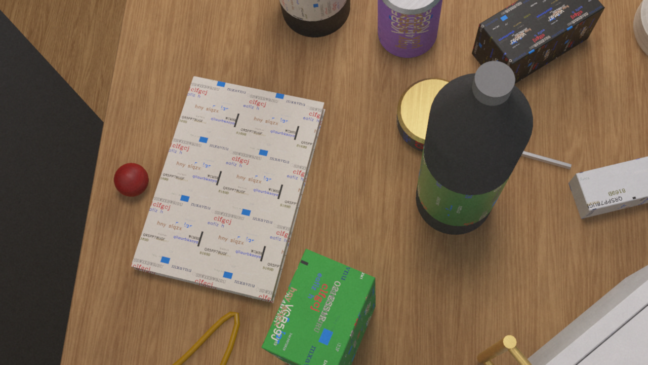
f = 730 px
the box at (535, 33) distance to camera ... 82.5 cm
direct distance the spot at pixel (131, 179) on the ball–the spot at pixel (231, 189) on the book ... 11.4 cm
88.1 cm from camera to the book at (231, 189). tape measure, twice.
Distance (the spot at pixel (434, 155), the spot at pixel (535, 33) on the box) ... 27.6 cm
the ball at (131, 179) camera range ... 87.5 cm
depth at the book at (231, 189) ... 88.1 cm
